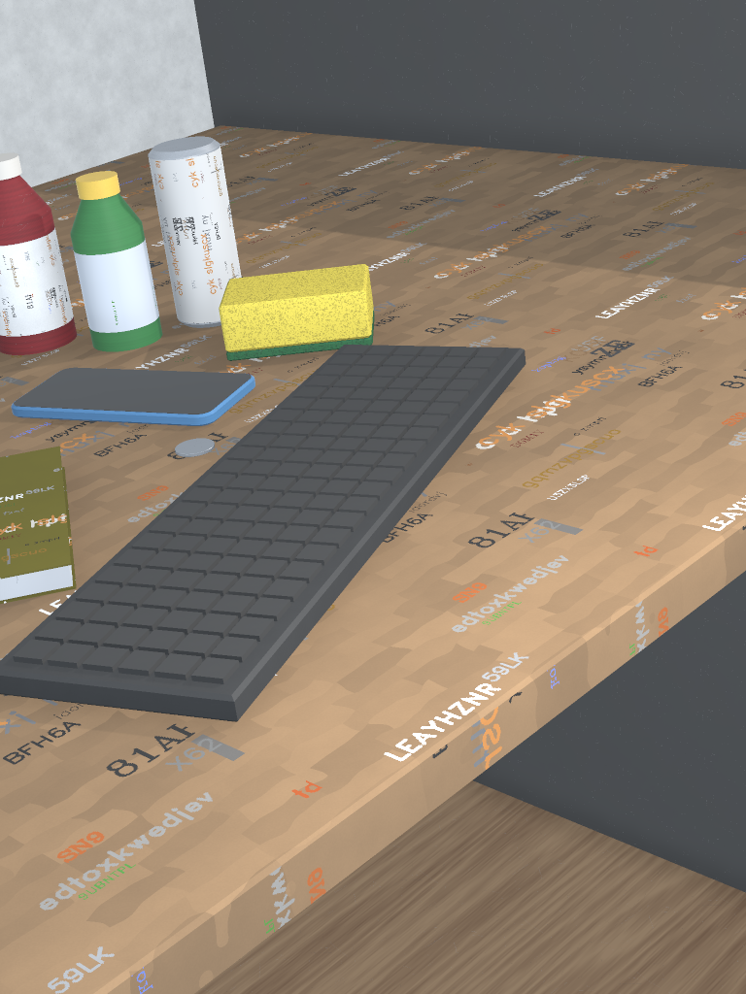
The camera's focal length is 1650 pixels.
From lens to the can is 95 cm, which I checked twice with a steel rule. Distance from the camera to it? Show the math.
Distance from the camera ≈ 95.0 cm (your figure)
No estimate is needed, so the answer is 95.0 cm.
